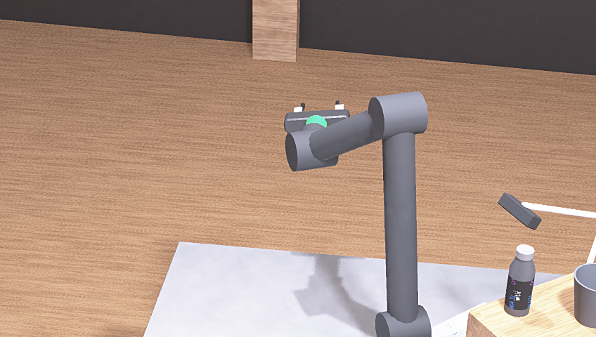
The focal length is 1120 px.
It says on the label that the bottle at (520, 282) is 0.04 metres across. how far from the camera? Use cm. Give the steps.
Actual size = 4.0 cm (from the question)
Edges: (507, 278), (534, 282)
Size in pixels = √((534 − 507)² + (282 − 278)²) = 27 px
Distance = focal length × actual size ÷ size in pixels = 1120 × 4.0 ÷ 27 = 165.9 cm
